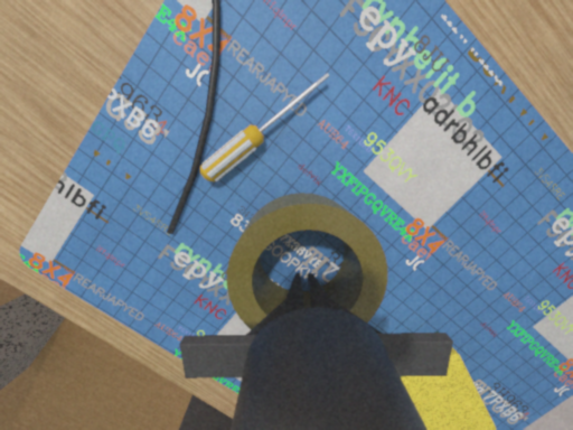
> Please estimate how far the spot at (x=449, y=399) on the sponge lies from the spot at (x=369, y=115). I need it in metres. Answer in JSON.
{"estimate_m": 0.263}
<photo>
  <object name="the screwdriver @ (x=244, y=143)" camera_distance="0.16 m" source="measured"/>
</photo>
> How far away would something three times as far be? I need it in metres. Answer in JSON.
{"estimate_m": 0.48}
